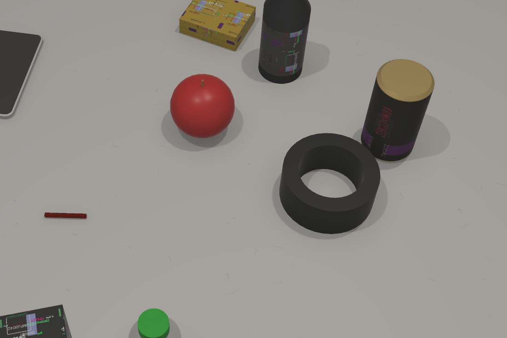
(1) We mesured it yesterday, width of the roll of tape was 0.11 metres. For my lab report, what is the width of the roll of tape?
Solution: 0.11 metres.
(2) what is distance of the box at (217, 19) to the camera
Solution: 1.126 metres.
